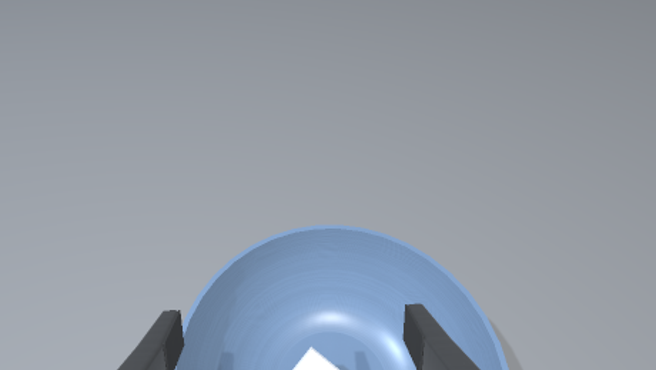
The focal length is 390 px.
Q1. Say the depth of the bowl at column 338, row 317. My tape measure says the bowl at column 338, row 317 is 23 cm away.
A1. 23 cm

